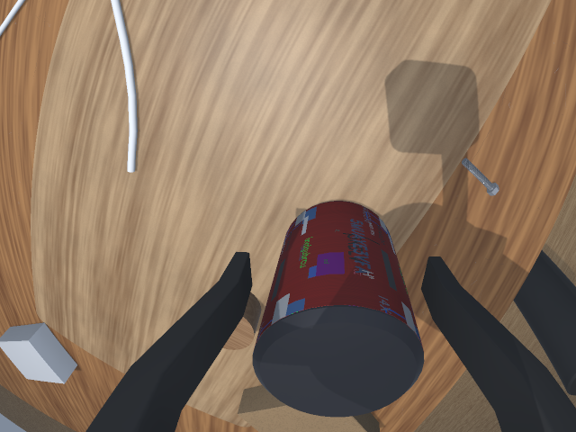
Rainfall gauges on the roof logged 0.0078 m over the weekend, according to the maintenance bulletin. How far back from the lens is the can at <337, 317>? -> 0.113 m
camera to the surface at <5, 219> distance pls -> 0.265 m
